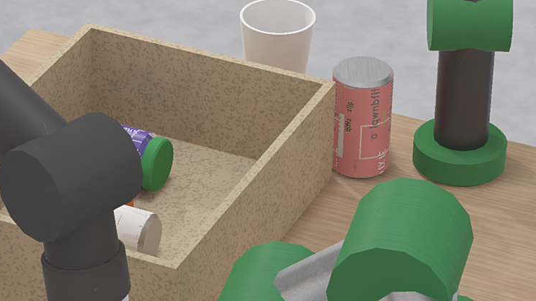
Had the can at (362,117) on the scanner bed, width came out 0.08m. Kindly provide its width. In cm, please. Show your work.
Real size = 8.0 cm (your figure)
So the width is 8.0 cm.
